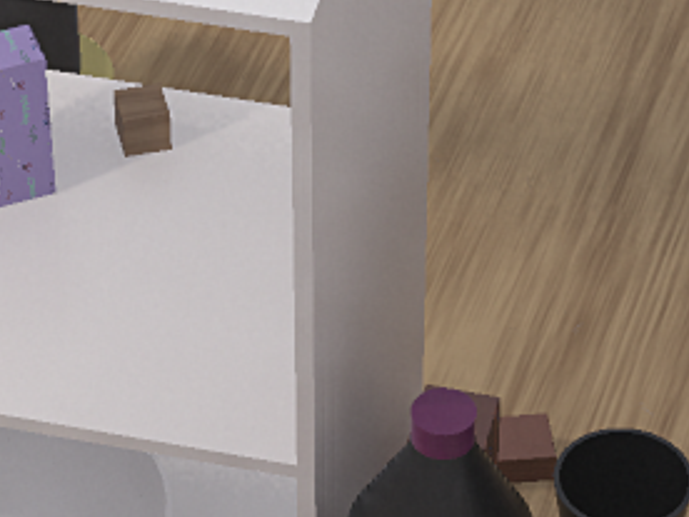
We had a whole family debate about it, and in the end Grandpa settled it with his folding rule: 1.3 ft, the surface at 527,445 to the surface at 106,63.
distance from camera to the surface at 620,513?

Depth: 6.3 ft.

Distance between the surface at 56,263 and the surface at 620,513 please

1.3 ft

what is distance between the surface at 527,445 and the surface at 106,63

The stated value is 1.3 ft.

